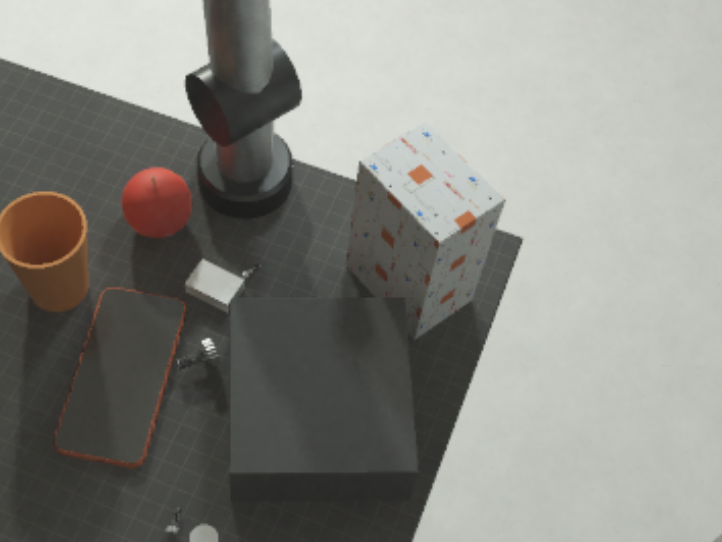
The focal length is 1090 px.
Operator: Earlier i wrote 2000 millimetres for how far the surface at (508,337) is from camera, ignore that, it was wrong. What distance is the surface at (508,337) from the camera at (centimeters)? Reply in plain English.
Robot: Around 172.5 centimeters.
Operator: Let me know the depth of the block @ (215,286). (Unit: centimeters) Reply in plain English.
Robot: Somewhere near 94.9 centimeters.
